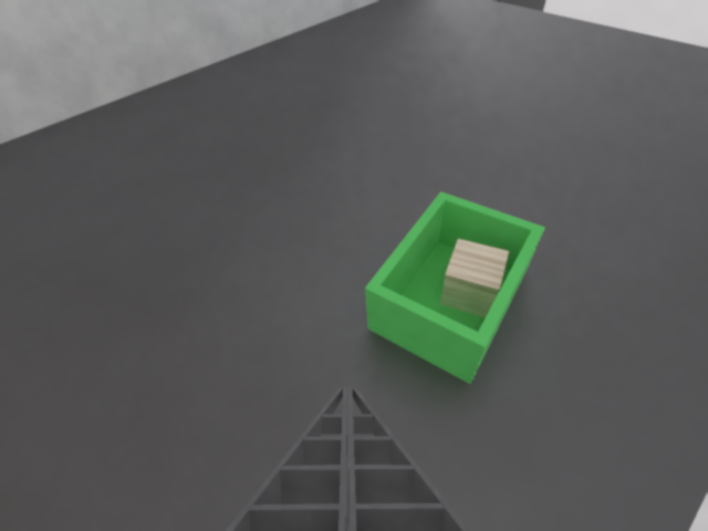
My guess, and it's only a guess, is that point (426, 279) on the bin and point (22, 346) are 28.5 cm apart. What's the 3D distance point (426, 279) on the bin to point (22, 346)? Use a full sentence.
Measured in 3D, the distance from point (426, 279) on the bin to point (22, 346) is 32.9 cm.

